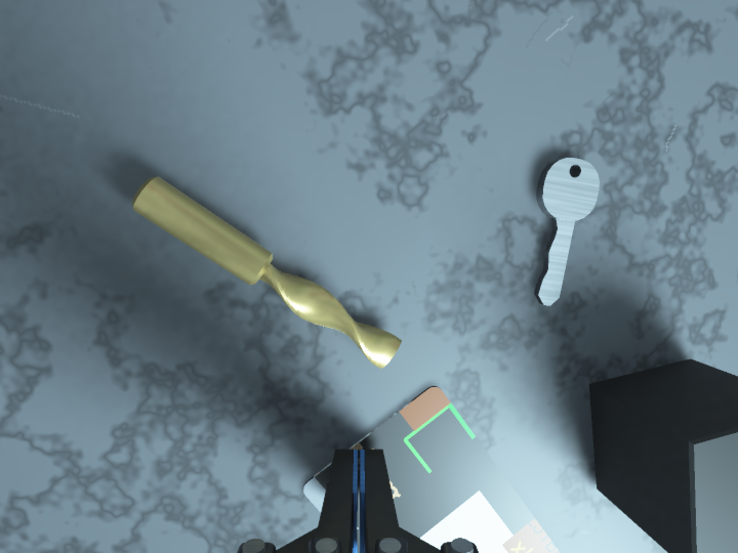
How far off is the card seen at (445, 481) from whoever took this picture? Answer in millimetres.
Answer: 150 millimeters
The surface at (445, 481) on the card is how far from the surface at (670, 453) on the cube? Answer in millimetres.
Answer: 66 millimeters
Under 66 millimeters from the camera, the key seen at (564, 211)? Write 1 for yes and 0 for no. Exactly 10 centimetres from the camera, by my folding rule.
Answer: 0
